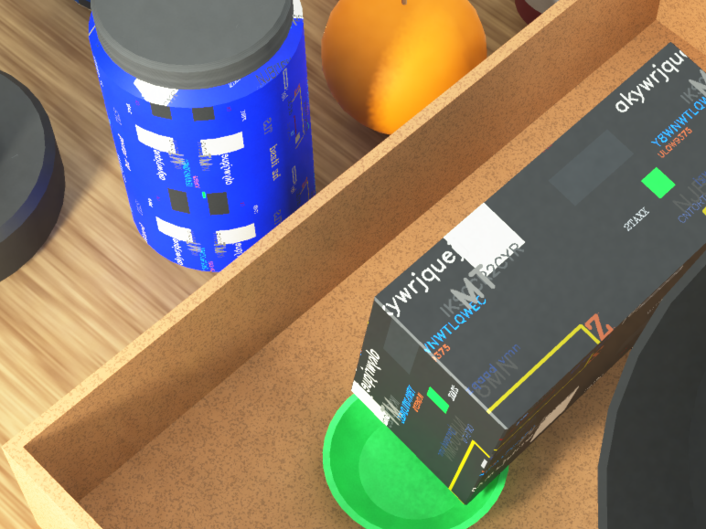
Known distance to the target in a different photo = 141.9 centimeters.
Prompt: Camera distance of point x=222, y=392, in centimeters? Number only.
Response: 73.4

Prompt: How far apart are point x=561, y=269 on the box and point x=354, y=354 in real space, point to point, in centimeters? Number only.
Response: 14.9

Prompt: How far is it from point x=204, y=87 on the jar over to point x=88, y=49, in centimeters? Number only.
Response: 20.6

